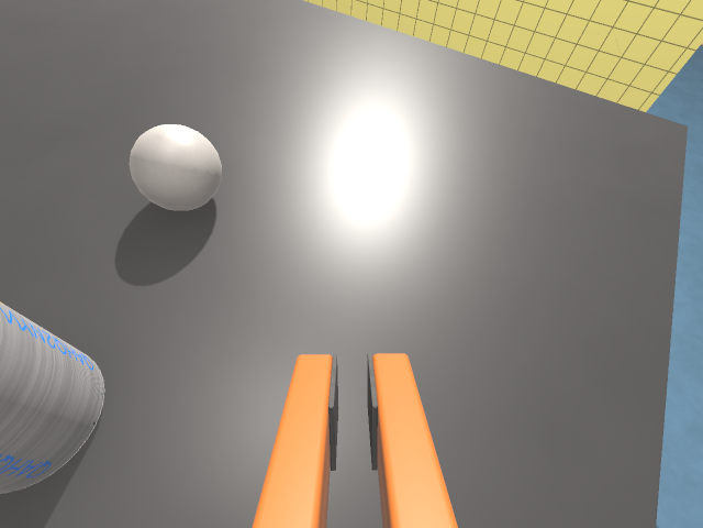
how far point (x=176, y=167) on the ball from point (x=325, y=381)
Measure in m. approximately 0.169 m
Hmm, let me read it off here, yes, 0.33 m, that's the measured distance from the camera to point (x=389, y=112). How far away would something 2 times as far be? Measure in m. 0.66 m
